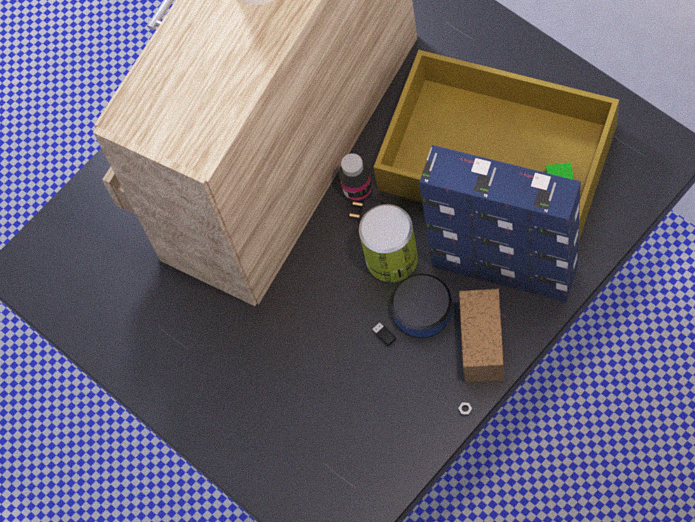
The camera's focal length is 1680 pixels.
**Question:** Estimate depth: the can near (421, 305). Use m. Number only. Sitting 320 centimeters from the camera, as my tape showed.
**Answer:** 3.2

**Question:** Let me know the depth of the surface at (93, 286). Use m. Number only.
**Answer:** 3.35

